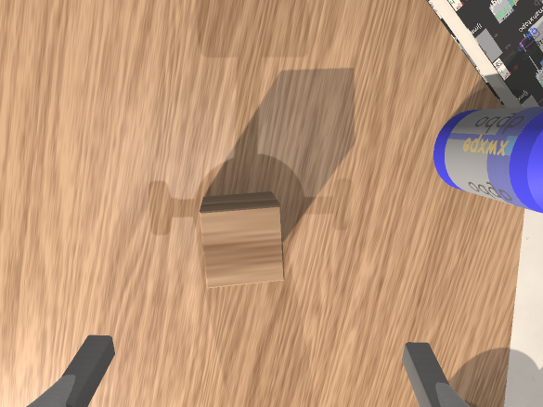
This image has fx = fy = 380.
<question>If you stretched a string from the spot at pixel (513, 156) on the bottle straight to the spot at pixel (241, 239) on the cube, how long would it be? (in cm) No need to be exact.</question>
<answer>16 cm</answer>
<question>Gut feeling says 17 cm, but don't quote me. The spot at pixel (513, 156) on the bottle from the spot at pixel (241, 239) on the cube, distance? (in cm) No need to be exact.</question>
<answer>16 cm</answer>
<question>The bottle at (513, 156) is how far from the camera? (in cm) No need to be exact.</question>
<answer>21 cm</answer>
